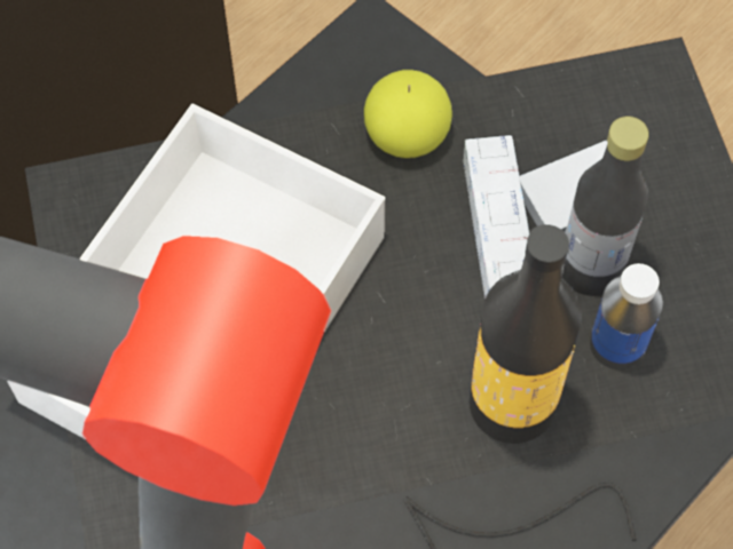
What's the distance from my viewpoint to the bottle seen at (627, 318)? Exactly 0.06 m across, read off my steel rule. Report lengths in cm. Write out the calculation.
Physical span = 6.0 cm (from the question)
Edges: (600, 306), (655, 327)
Span in the image = √((655 - 600)² + (327 - 306)²) = 59 px
Focal length ≈ 1540 px
Distance from the camera = focal length · physical span / span in the image = 1540 · 6.0 / 59 = 156.6 cm
